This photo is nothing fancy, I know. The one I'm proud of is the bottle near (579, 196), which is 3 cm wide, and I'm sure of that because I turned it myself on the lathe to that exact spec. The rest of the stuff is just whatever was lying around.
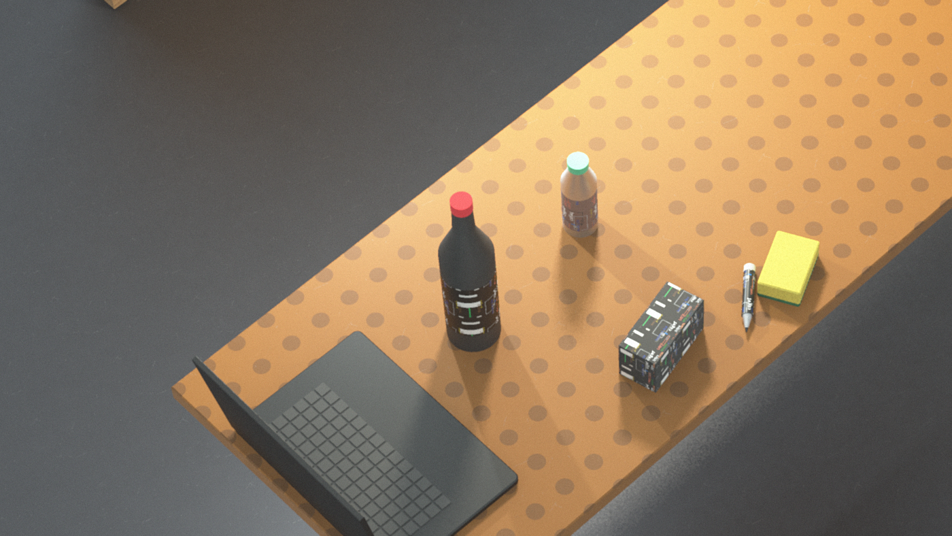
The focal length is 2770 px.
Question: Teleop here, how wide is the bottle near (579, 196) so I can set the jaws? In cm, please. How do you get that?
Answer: Real span = 3.0 cm, as given
So the width is 3.0 cm.
